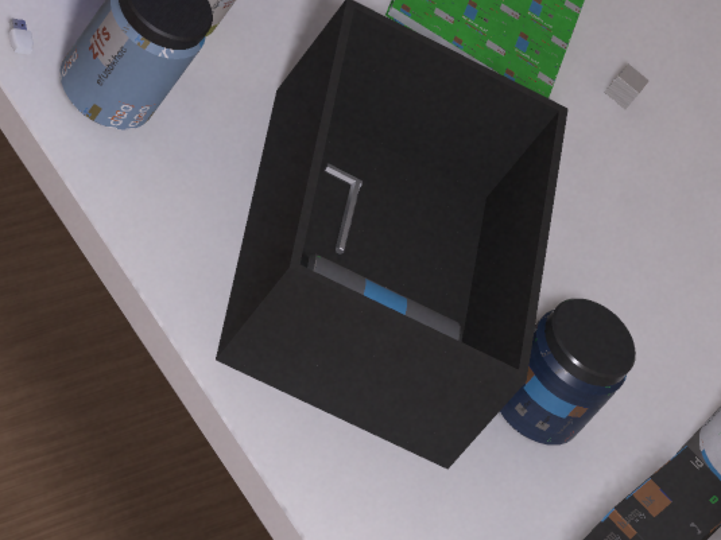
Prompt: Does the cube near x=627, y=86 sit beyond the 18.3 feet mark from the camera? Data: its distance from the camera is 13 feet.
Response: no

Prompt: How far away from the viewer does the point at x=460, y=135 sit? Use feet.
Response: 12.3 feet.

